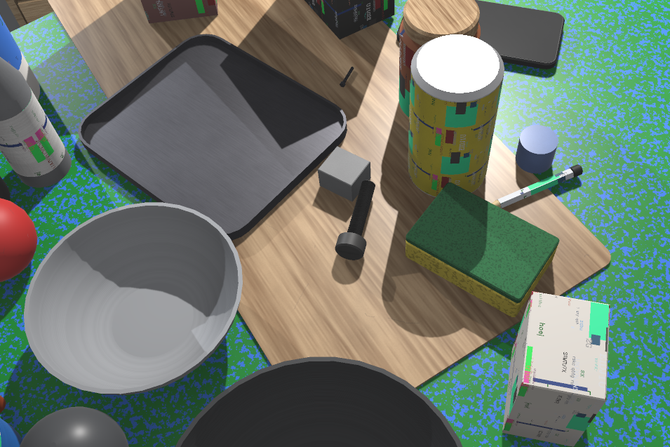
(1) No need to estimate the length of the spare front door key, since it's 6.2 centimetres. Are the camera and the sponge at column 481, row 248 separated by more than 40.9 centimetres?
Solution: Yes
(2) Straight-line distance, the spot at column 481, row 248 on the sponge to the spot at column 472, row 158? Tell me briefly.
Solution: That's roughly 7.1 centimetres.
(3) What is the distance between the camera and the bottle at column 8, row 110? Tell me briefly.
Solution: Close to 55.6 centimetres.
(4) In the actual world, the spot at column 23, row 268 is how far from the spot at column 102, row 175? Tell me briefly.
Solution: About 10.9 centimetres.
